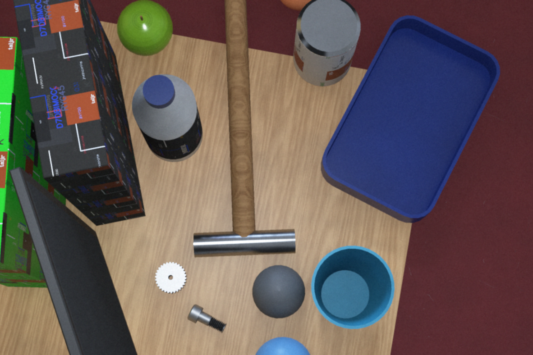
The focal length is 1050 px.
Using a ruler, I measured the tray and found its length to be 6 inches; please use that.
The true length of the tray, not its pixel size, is 6 inches.
